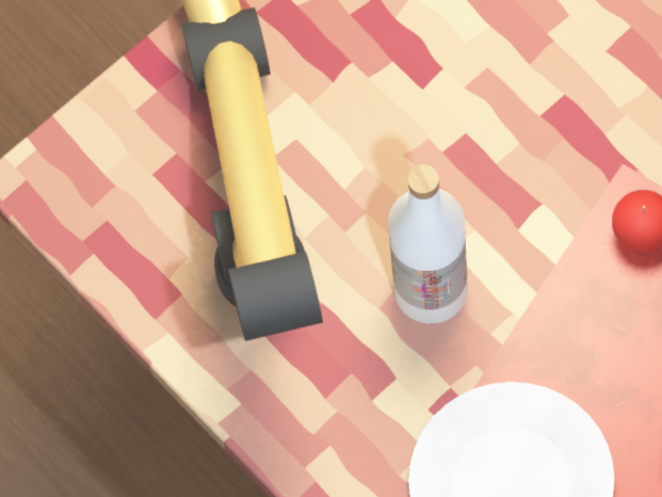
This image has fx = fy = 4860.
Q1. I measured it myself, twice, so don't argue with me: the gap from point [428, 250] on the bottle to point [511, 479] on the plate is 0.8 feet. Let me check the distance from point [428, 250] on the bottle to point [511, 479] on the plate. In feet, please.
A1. 0.8

